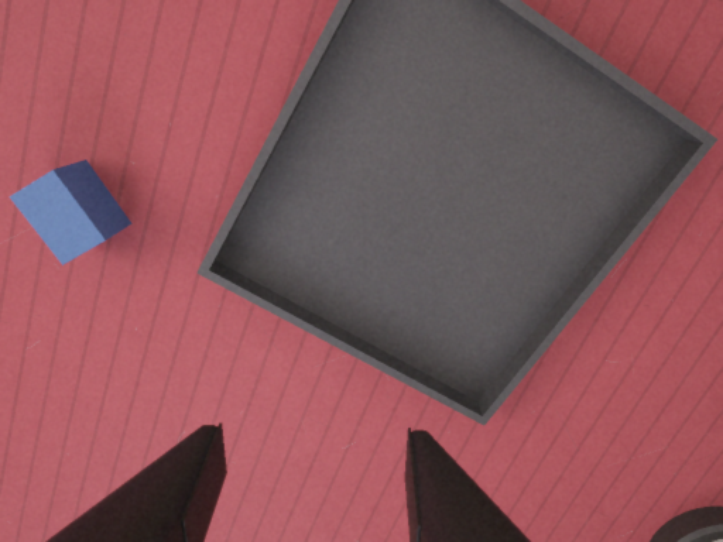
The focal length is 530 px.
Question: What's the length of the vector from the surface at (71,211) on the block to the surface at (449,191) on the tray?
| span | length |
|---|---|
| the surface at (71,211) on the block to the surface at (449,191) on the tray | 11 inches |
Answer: 11 inches

